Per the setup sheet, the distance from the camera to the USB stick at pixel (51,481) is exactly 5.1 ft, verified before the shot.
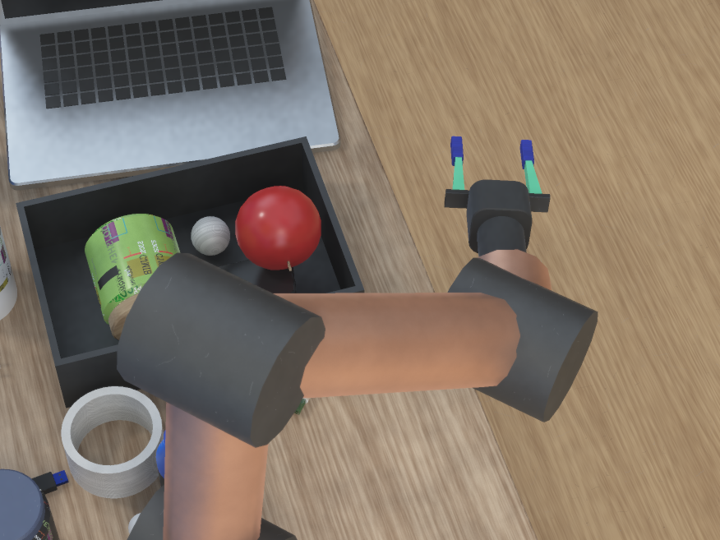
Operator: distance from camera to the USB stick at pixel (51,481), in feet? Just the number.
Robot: 5.1
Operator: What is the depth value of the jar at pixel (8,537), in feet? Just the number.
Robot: 4.6
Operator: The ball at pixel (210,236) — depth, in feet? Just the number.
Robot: 5.5
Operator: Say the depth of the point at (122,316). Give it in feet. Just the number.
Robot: 5.1
